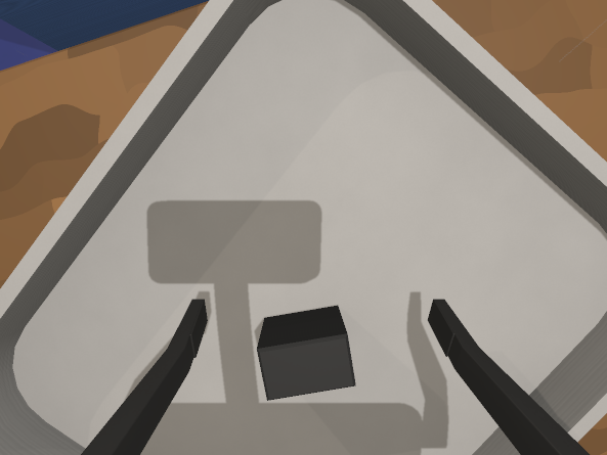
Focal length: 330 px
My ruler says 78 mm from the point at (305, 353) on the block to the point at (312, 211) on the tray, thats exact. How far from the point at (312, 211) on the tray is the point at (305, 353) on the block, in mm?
78 mm

